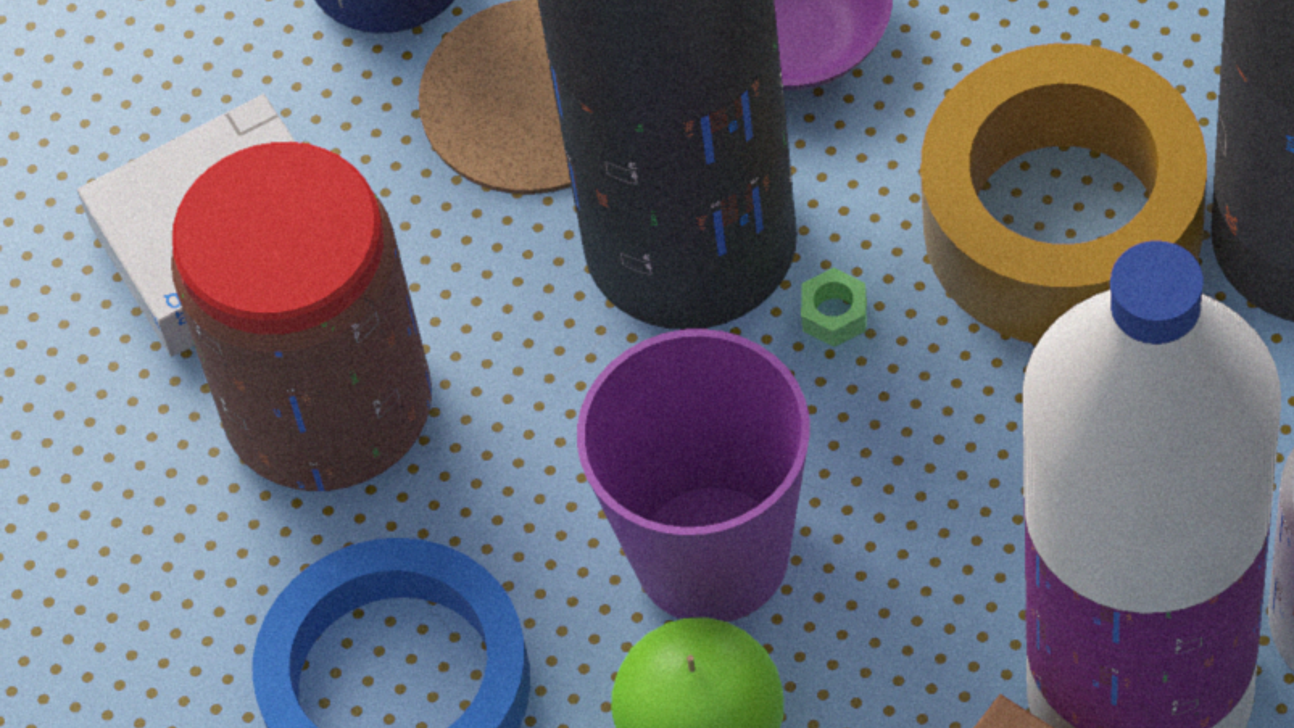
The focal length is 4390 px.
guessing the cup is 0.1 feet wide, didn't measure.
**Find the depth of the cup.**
Depth: 5.7 feet.

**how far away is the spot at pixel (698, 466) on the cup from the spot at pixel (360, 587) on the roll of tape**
0.5 feet

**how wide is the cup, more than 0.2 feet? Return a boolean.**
true

